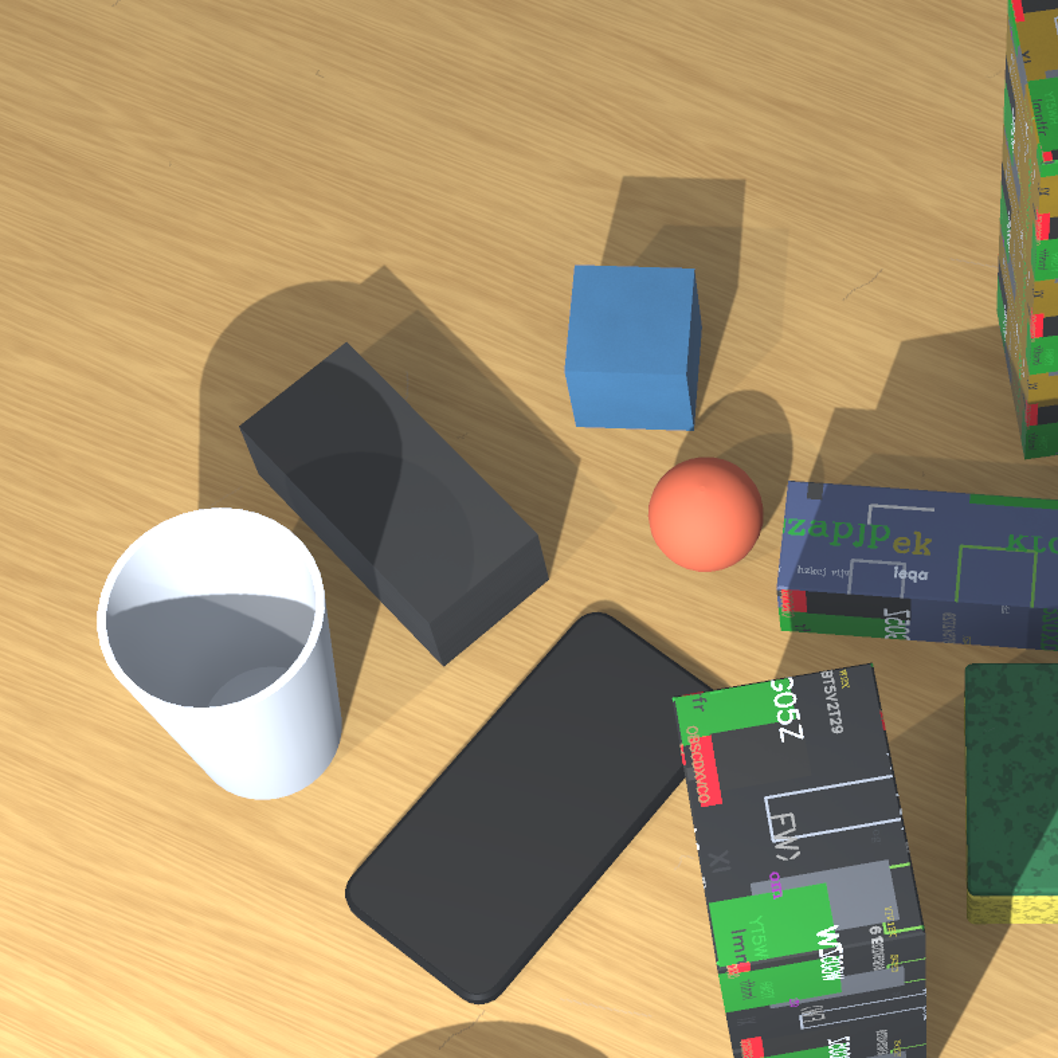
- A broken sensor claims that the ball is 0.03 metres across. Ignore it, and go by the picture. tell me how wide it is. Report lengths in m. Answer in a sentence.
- I'd put it at 0.04 metres.
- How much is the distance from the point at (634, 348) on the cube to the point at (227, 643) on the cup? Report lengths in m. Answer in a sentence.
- That's roughly 0.18 metres.
